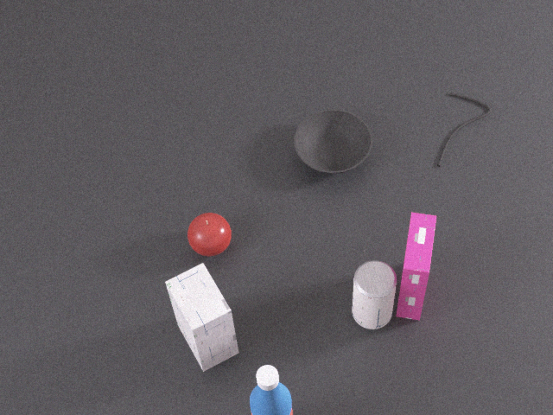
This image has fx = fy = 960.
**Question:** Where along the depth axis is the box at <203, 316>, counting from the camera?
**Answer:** 1.42 m

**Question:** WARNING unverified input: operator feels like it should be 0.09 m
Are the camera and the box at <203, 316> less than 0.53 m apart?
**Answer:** no

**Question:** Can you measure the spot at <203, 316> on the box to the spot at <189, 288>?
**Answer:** 0.05 m

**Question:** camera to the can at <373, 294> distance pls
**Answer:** 1.47 m

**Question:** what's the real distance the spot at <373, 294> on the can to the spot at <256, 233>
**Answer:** 0.29 m

